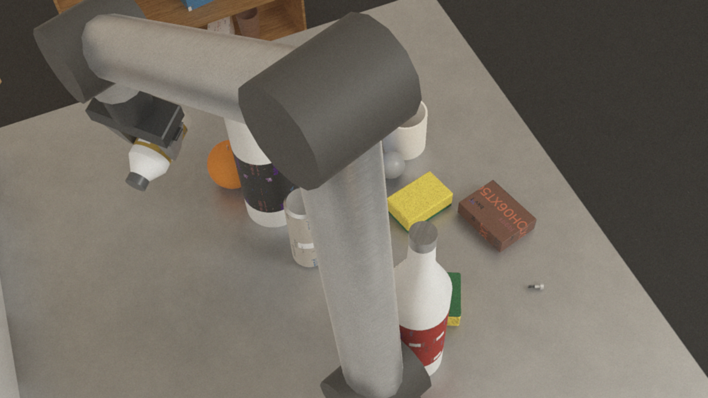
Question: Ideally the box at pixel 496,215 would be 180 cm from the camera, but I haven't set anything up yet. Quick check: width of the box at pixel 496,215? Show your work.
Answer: Depth: about 113.7 cm
Endpoints: (473, 192), (520, 237)
Size in pixels = sqrt((520 - 473)^2 + (237 - 192)^2) = 65 px
Focal length: about 780 px
Actual size = depth * size in pixels / focal length = 113.7 * 65 / 780 = 9.5 cm
